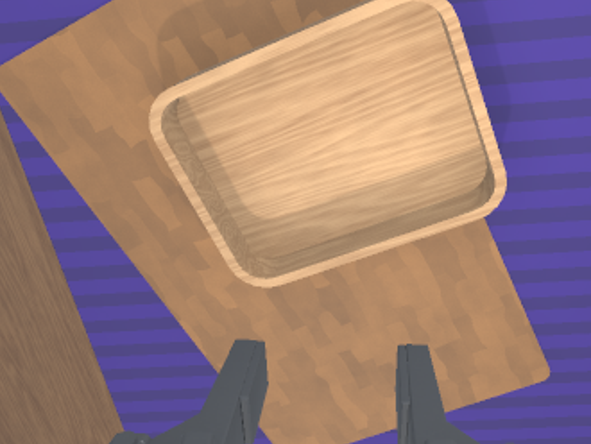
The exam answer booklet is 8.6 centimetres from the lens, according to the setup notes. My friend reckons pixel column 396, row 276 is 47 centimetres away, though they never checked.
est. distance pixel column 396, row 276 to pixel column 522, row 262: 8.8 centimetres
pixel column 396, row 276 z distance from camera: 36.8 centimetres
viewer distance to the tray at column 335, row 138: 32.4 centimetres
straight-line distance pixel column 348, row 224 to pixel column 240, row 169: 7.9 centimetres
